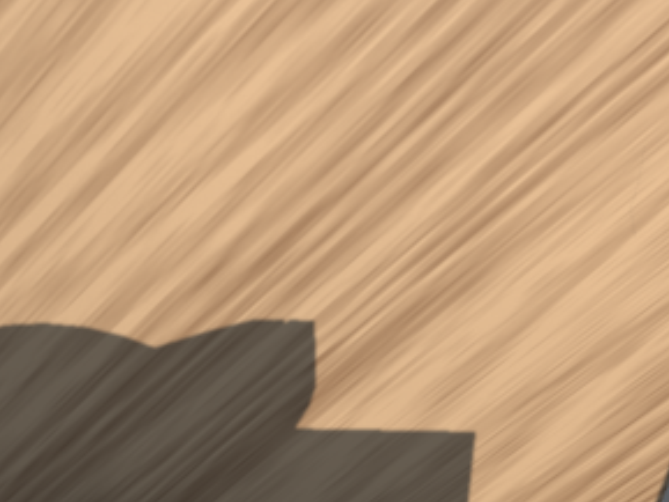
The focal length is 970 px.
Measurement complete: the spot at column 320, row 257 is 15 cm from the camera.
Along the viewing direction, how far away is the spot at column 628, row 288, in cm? 15.2
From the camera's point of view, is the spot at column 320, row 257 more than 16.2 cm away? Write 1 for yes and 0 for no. 0
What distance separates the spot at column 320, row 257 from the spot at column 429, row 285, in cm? 1.8
